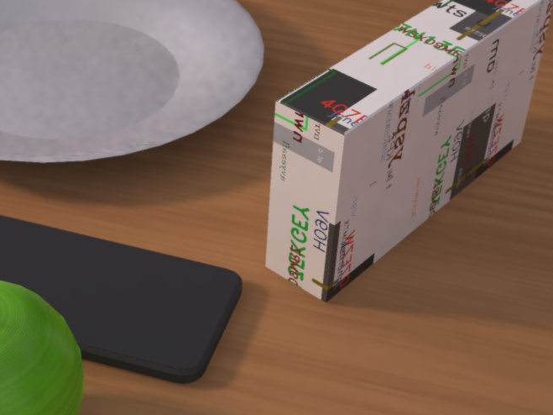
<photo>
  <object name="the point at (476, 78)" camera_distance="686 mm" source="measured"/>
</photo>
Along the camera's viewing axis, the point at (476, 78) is 686 mm out.
